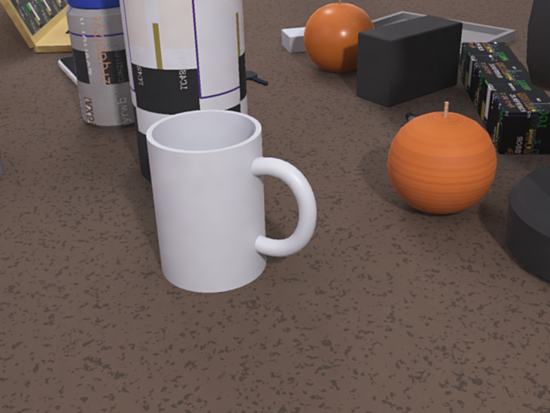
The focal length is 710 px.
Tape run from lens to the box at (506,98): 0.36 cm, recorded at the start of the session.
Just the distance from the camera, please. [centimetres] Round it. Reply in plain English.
That 0.36 cm doesn't fit this picture. I'd estimate 59 cm.
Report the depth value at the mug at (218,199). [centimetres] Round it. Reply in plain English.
The camera is 39 cm from the mug at (218,199).
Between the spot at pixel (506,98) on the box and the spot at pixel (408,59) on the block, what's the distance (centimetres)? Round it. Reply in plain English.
Just about 12 cm.
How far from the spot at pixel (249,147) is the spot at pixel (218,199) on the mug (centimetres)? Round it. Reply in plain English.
Around 3 cm, point to point.
